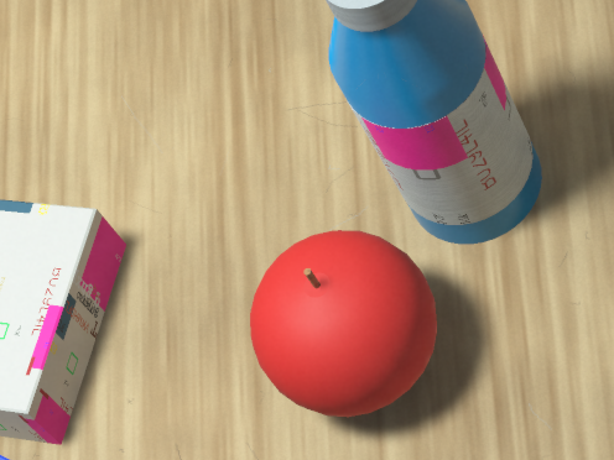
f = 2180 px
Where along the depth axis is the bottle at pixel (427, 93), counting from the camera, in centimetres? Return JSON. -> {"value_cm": 69.7}
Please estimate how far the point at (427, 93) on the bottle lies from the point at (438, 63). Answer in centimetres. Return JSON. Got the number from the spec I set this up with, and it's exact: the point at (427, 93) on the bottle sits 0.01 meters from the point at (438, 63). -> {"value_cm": 1}
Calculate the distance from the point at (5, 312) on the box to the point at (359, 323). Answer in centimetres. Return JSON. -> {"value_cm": 14.2}
